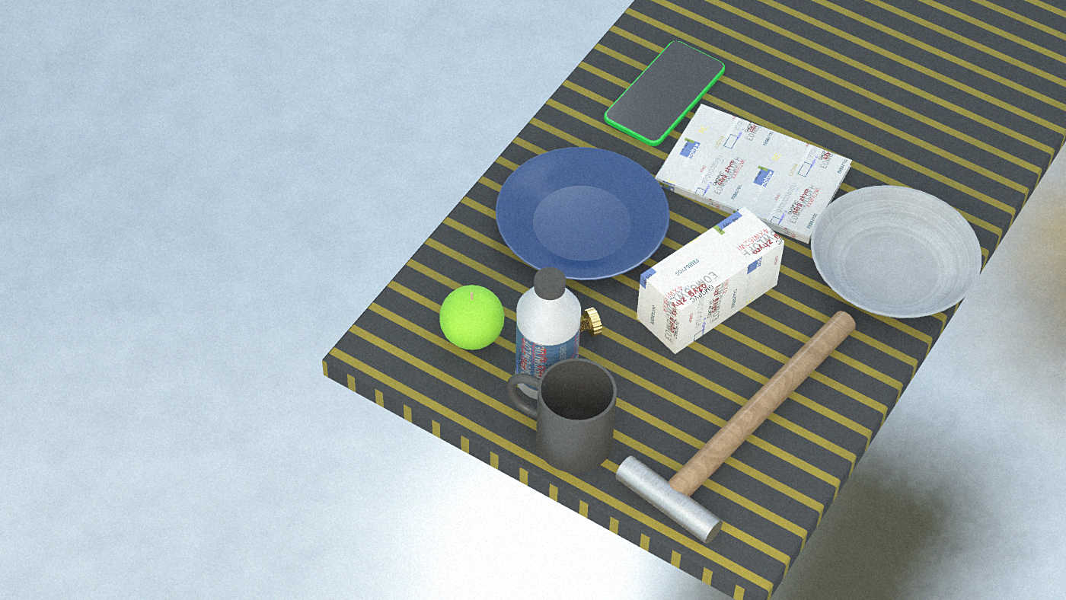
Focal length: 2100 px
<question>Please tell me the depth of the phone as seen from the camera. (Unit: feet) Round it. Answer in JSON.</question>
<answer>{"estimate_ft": 8}</answer>
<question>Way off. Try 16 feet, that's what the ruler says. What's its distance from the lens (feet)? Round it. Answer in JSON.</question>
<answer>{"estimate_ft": 16}</answer>
